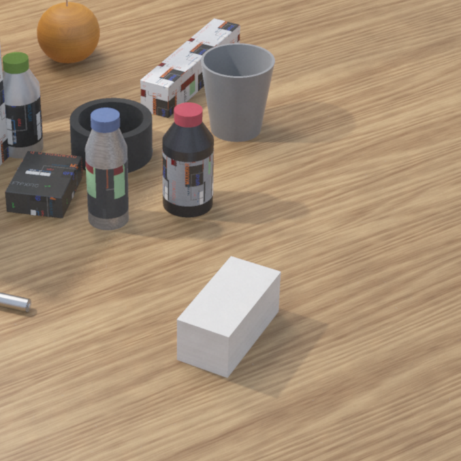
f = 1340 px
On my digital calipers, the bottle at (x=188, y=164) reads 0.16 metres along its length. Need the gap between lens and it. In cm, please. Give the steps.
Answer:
True span = 16.0 cm (as stated)
Edge pixels: (188, 102), (188, 217)
Span in the image = 217 - 102 = 115 px
Distance from the camera = focal length * true span / span in the image = 1340 * 16.0 / 115 = 186.4 cm
